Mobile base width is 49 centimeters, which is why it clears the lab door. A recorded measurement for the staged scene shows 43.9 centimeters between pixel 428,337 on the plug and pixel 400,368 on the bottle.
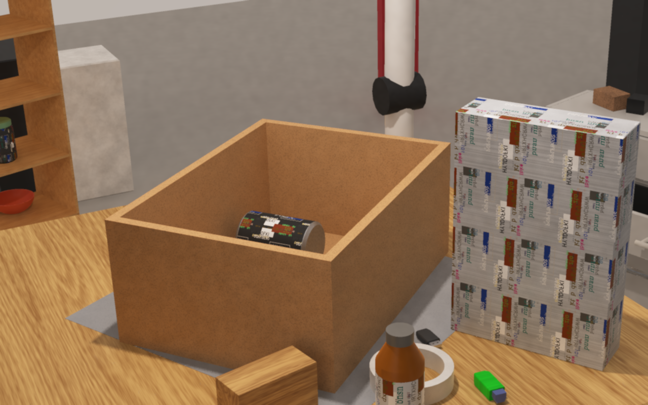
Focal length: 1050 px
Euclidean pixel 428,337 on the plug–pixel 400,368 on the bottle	43.9 centimeters
